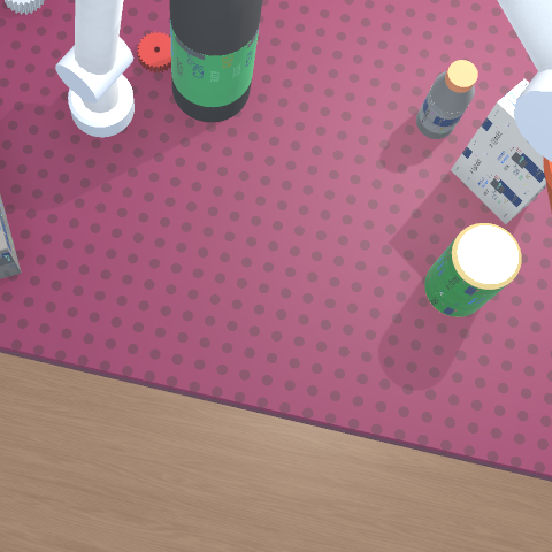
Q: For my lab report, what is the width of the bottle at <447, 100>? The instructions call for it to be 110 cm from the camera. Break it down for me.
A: Depth ≈ 104.4 cm
Edges: (431, 90), (466, 109)
Size in pixels = √((466 − 431)² + (109 − 90)²) = 40 px
Focal length ≈ 1010 px
Real size = depth × size in pixels / focal length = 104.4 × 40 / 1010 = 4.1 cm
